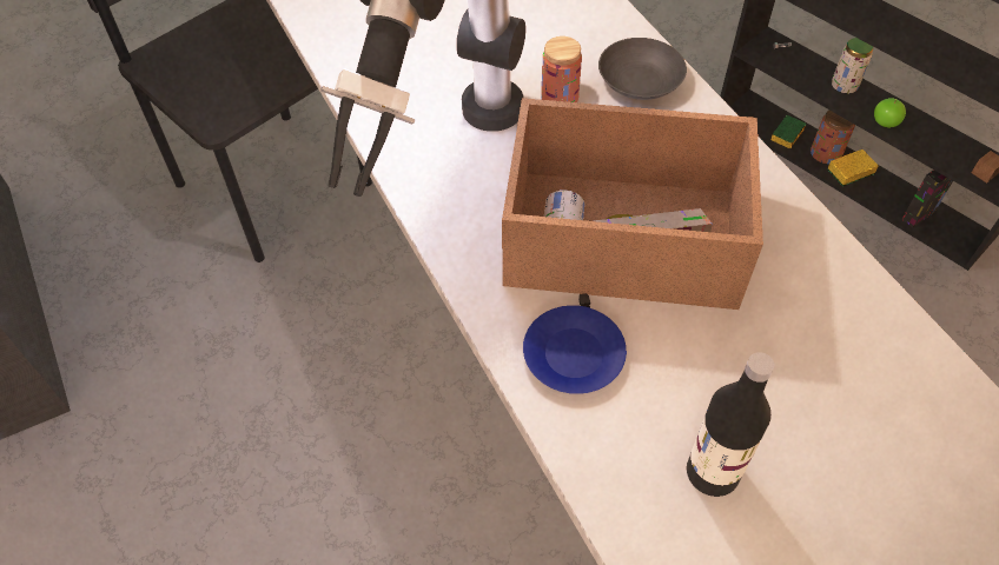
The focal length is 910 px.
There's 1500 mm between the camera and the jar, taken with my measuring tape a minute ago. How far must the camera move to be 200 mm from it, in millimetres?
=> 1300 mm
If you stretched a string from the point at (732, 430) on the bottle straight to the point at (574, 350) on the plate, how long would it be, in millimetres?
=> 316 mm
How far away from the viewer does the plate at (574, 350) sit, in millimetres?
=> 1293 mm
